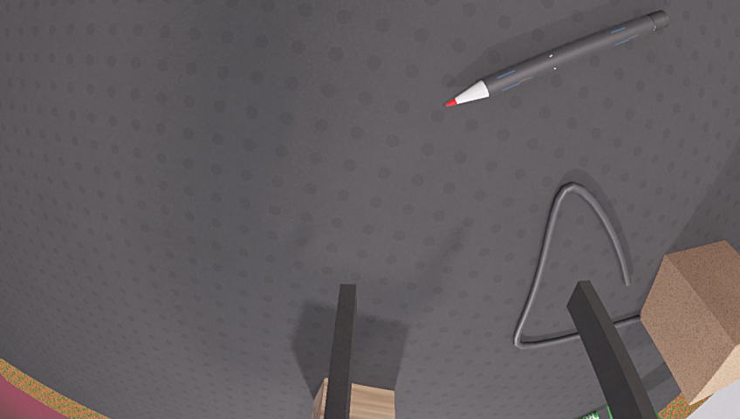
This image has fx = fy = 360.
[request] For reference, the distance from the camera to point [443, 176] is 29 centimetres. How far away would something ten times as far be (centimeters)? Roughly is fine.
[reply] That comes to 290 centimetres.
